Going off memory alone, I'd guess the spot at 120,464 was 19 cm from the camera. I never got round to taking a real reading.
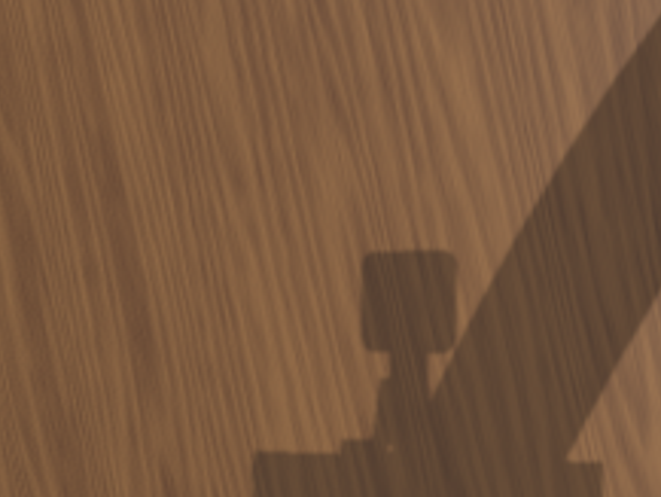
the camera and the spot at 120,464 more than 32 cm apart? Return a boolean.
True
